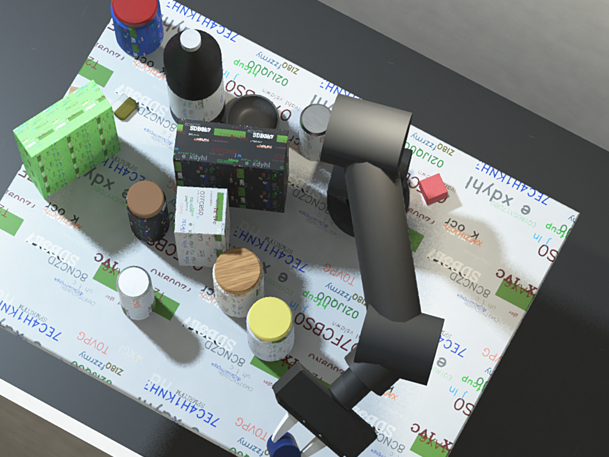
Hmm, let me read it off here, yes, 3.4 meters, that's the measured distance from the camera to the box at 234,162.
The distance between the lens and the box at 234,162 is 3.4 meters.
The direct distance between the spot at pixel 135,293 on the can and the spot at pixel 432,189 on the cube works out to 0.4 meters.
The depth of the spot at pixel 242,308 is 3.5 meters.
